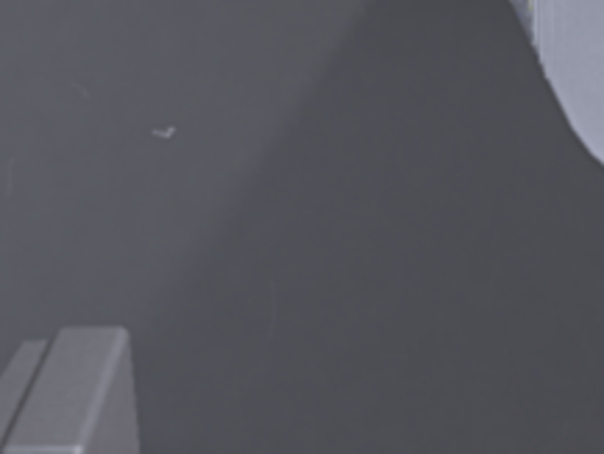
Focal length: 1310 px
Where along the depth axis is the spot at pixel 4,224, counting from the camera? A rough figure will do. 0.37m
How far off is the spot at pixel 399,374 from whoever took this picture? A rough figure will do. 0.39m
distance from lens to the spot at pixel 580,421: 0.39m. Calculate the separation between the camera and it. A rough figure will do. 0.39m
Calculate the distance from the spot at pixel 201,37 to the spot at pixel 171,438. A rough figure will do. 0.12m
